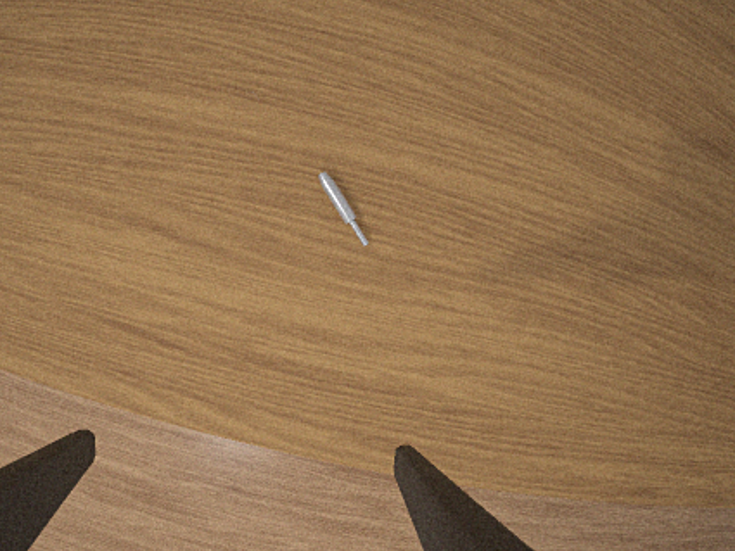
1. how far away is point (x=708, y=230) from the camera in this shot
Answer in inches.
14.1 inches.
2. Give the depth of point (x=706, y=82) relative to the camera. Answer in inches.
13.9 inches.
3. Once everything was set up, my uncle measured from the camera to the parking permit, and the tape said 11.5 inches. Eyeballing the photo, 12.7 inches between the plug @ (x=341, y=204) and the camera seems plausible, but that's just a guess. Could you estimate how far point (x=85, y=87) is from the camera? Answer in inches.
11.1 inches.
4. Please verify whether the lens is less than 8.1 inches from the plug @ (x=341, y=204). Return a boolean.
False
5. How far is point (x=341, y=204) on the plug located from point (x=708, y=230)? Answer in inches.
12.2 inches.
